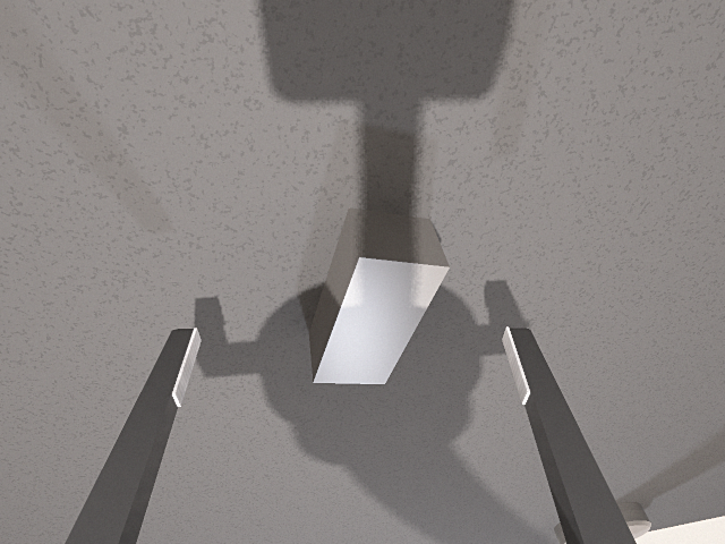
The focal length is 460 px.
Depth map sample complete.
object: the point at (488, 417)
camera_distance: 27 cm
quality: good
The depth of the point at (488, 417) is 27 cm.
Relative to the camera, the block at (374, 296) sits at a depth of 14 cm.
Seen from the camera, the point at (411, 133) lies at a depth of 13 cm.
